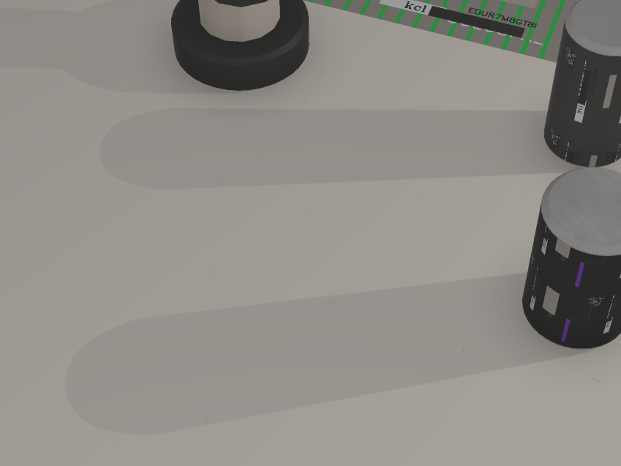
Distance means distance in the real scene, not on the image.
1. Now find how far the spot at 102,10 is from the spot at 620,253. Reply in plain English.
The straight-line distance between the spot at 620,253 and the spot at 102,10 is 0.529m.
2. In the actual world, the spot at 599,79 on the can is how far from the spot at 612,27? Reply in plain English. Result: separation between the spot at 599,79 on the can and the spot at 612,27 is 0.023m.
Going straight from the spot at 599,79 on the can to the spot at 612,27 covers 0.023m.
